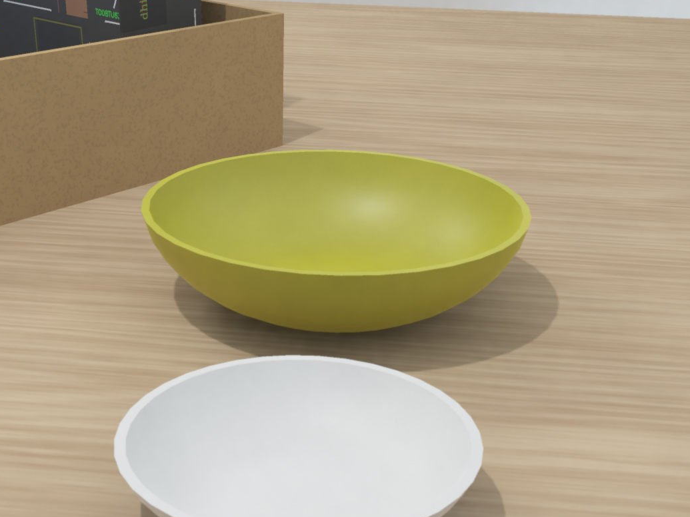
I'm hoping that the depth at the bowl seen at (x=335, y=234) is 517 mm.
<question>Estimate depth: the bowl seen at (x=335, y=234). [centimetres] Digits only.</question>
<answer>51.1</answer>
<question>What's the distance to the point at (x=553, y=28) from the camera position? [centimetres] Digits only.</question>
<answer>105.2</answer>
